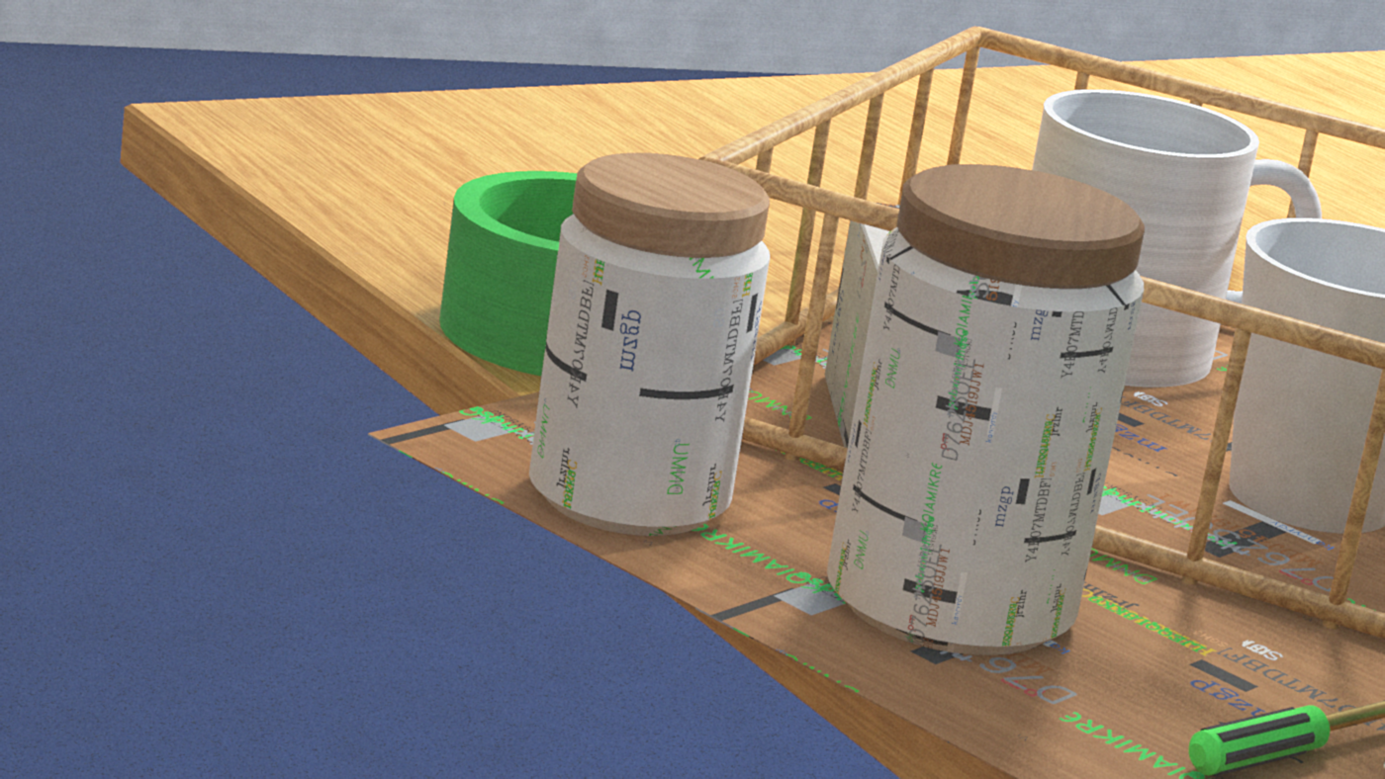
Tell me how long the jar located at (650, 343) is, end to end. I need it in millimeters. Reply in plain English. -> The span of the jar located at (650, 343) along its longest direction is 122 millimeters.
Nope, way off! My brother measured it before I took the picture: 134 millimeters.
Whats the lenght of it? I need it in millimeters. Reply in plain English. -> The overall length of the jar located at (650, 343) works out to 134 millimeters.
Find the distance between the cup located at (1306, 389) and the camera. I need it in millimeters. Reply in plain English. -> The camera sees the cup located at (1306, 389) at a depth of 1185 millimeters.
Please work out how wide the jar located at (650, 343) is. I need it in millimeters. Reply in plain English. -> Measured across, the jar located at (650, 343) comes to 72 millimeters.
